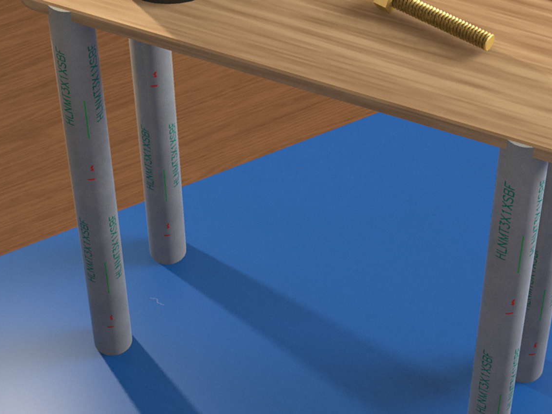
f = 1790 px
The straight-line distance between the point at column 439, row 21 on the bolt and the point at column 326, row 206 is 30 centimetres.
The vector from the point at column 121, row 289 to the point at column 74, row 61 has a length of 17 centimetres.
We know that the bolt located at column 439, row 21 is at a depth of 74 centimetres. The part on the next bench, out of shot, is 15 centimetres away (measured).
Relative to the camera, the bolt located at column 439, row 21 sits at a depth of 74 centimetres.
